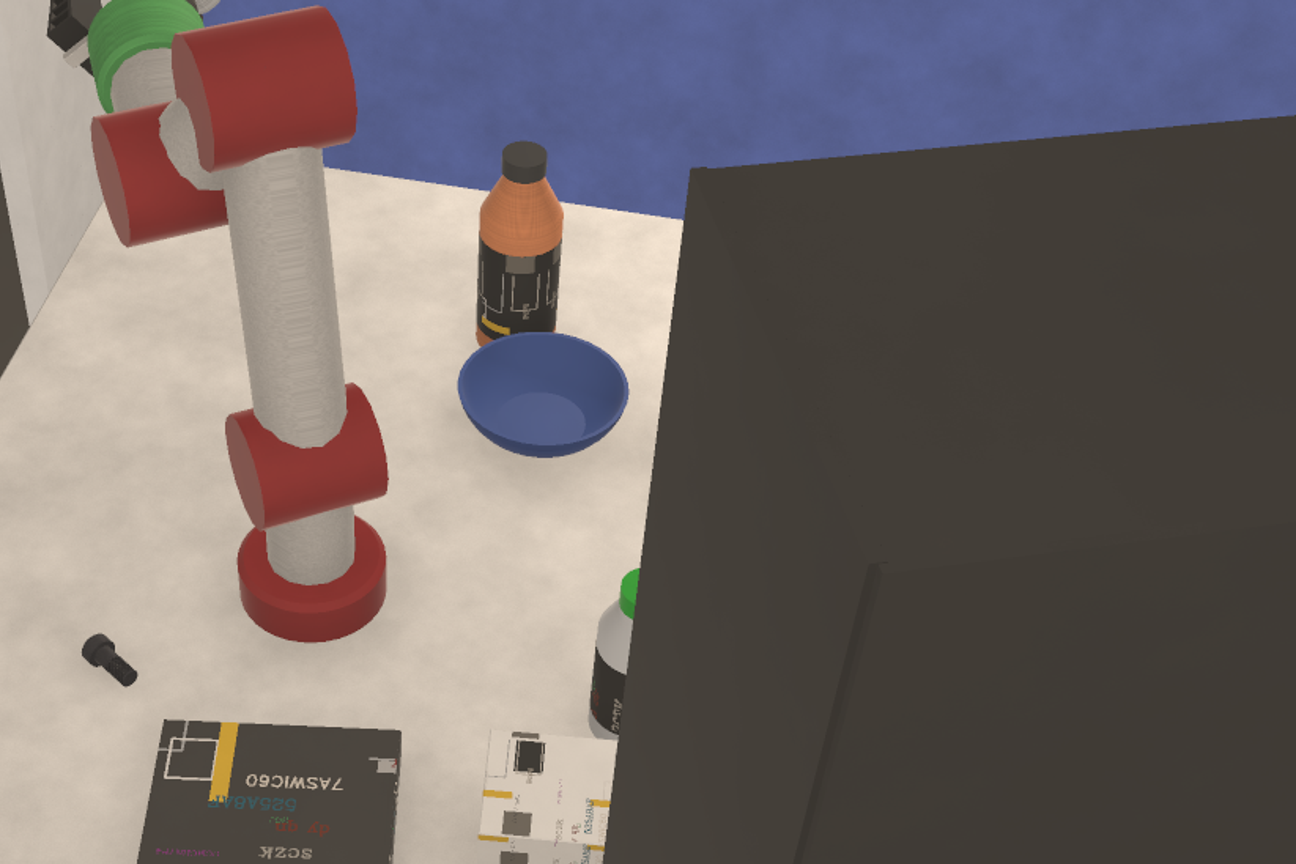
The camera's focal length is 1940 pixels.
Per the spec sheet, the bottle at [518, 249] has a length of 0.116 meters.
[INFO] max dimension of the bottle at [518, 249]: 0.116 meters
